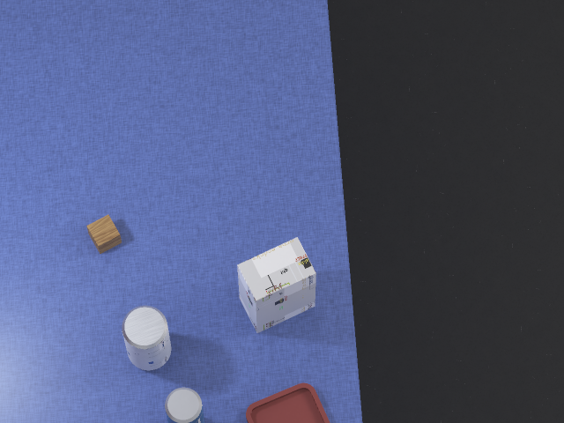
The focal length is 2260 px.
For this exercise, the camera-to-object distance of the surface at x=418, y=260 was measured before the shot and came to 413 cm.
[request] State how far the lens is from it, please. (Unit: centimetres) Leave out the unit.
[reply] 413
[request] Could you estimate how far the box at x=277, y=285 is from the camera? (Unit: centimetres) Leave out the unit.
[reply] 323
